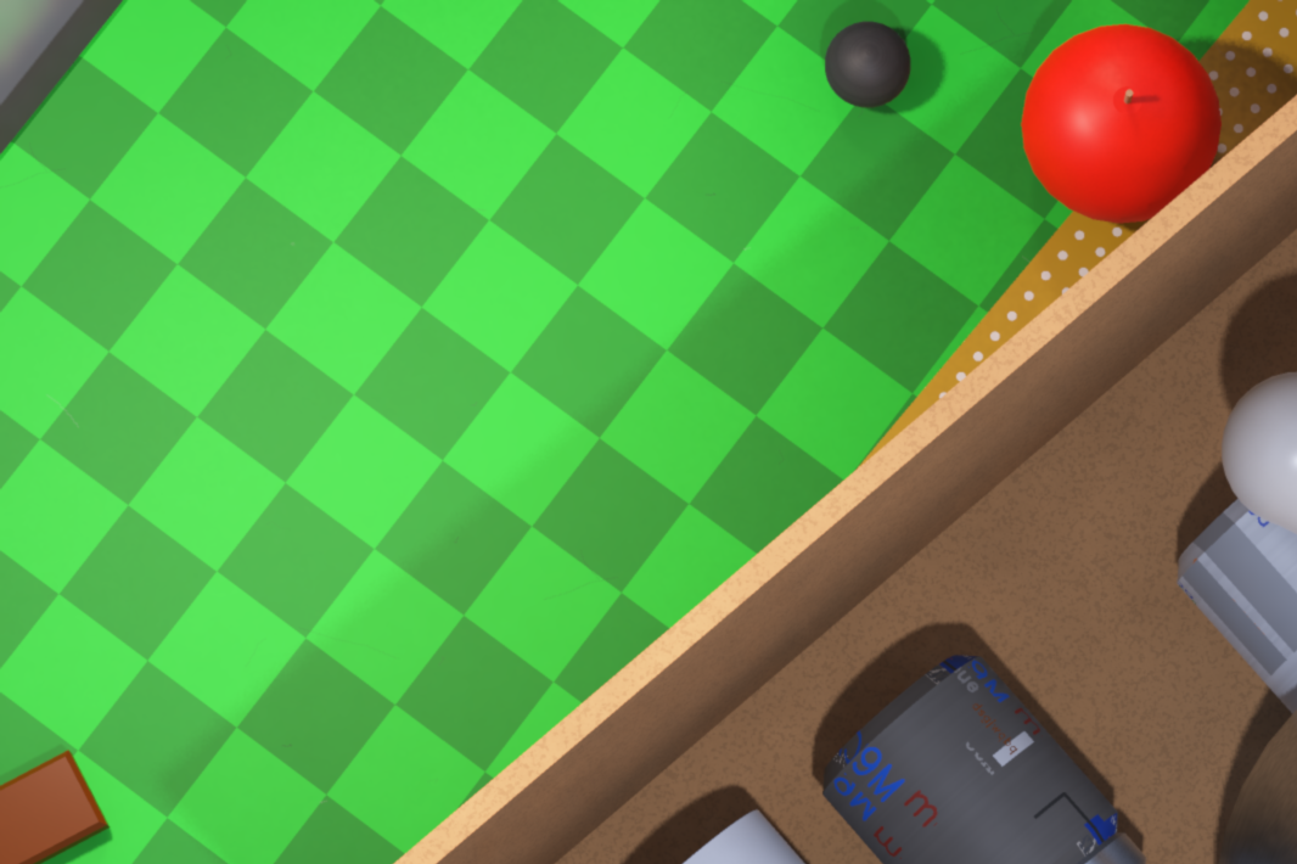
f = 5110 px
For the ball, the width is 0.03 meters.
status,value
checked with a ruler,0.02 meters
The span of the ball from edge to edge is 0.02 meters.
